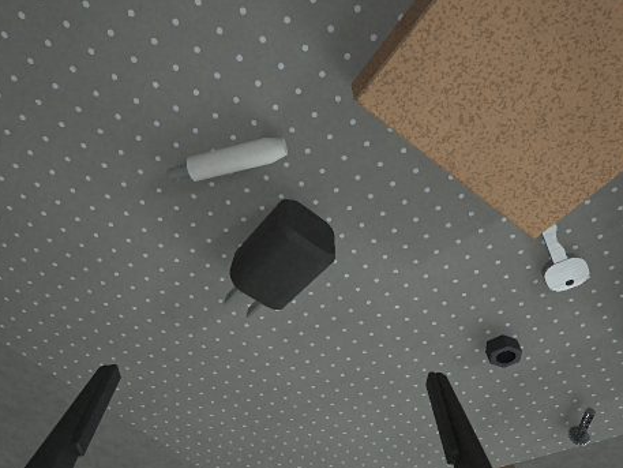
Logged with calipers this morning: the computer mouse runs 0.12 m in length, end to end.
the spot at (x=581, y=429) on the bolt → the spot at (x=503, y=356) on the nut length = 0.091 m.
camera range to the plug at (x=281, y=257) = 0.169 m.
